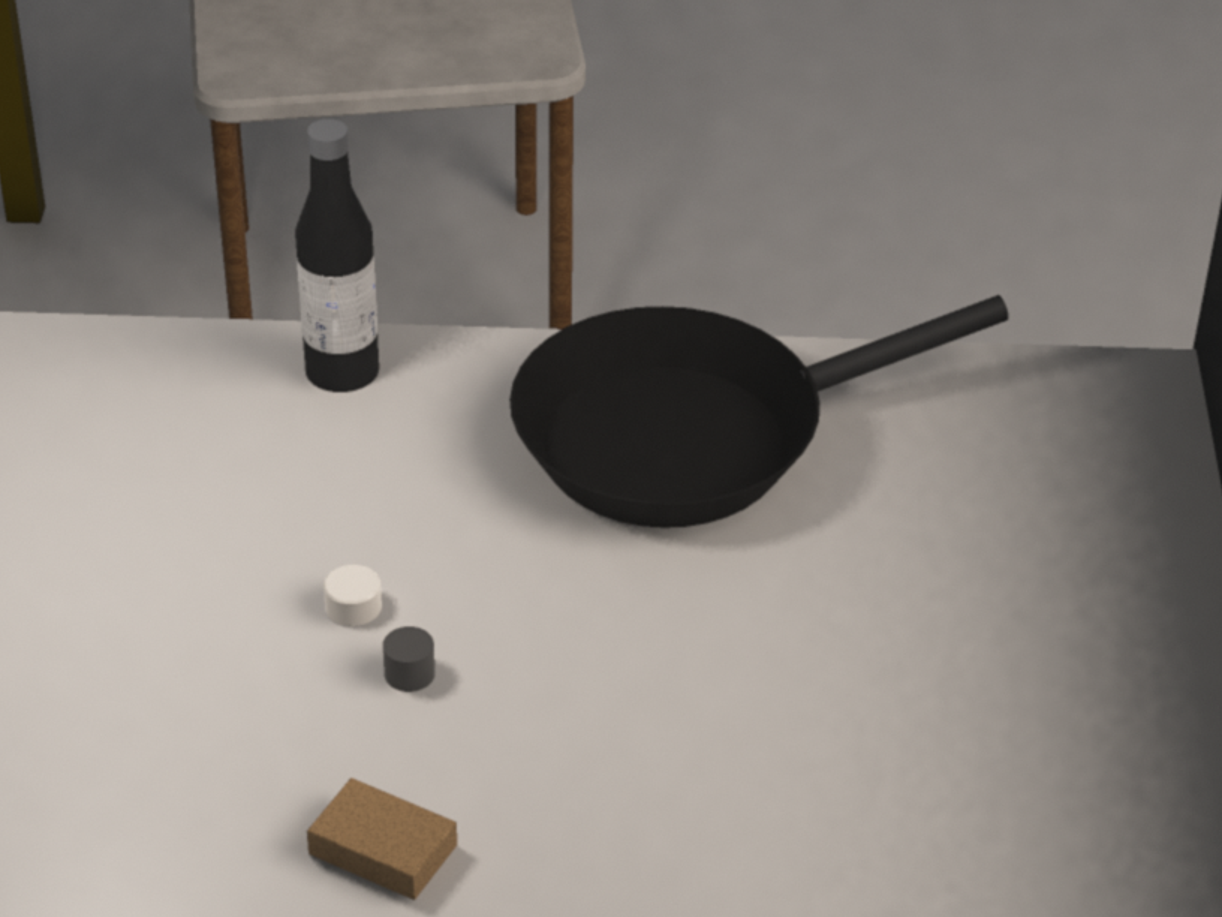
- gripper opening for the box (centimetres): 6
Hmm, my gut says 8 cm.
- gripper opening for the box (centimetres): 6
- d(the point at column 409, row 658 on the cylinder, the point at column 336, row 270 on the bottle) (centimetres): 35
